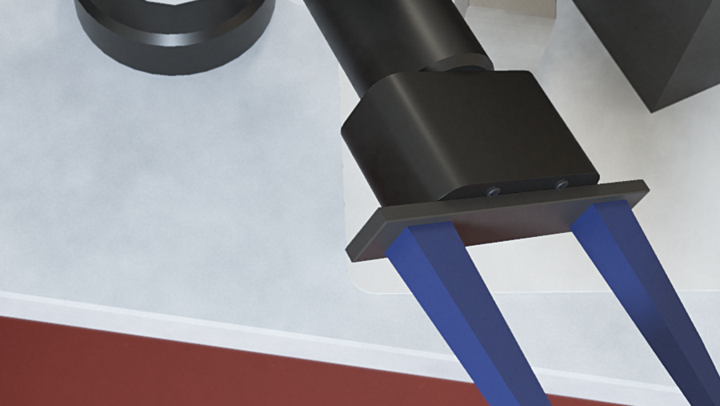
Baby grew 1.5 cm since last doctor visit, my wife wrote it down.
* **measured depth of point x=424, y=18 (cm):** 44.5
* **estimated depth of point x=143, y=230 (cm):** 60.3
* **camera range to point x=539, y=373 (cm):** 58.8
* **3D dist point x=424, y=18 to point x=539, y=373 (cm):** 21.2
